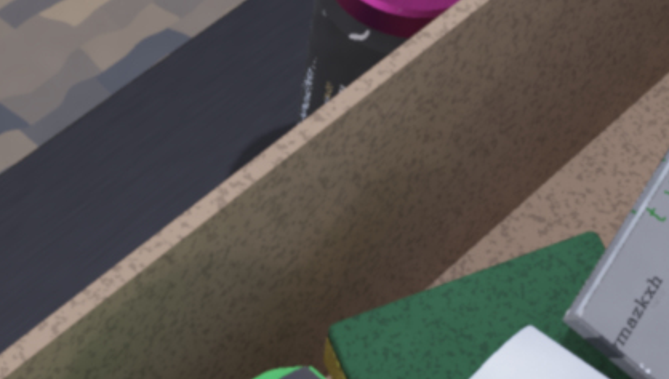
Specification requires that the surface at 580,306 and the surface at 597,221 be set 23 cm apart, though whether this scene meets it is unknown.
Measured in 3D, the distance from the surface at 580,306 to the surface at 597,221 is 21.7 cm.
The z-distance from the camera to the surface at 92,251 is 76.2 cm.
